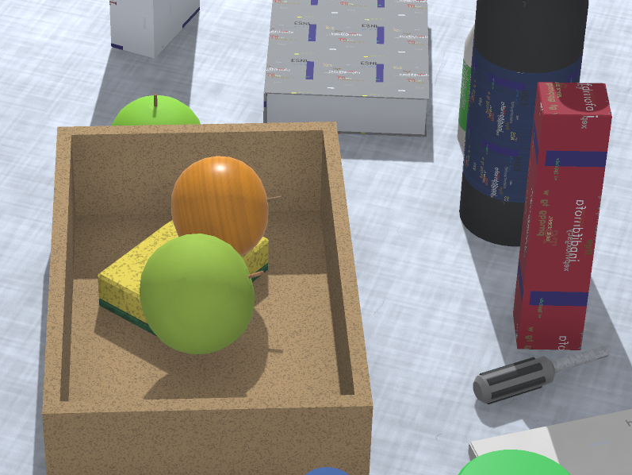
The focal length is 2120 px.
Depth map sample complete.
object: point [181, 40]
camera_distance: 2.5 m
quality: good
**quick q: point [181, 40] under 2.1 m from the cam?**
no

